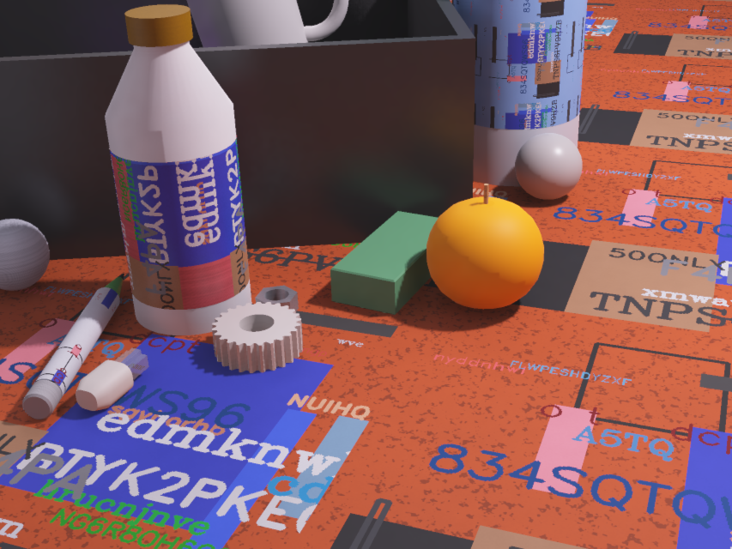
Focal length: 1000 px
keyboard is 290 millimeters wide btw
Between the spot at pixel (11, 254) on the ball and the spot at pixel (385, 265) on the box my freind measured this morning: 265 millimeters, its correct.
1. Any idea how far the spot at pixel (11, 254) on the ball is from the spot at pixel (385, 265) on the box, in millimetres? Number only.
265
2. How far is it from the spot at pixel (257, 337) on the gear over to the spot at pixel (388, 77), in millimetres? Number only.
230
